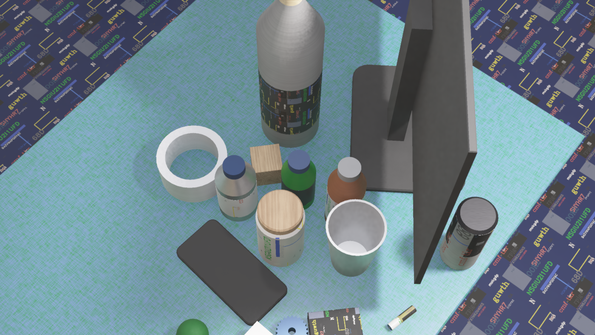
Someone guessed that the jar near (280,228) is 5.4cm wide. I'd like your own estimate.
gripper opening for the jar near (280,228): 6.1cm
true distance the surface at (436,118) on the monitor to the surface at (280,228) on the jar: 24.3cm
